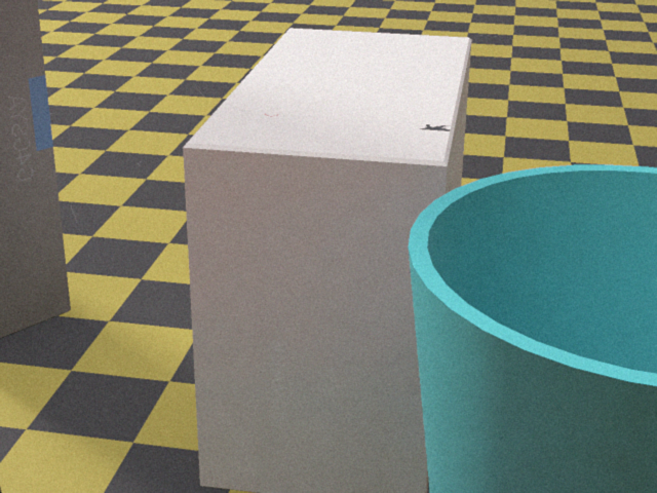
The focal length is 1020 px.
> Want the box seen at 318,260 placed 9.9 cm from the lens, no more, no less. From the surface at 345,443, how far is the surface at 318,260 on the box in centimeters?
Approx. 4.8 cm.
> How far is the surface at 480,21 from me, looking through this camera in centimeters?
Approx. 73 cm.
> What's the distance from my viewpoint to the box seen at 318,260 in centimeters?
Approx. 22.4 cm.
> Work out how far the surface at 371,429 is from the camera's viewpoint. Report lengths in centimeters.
Approx. 24 cm.
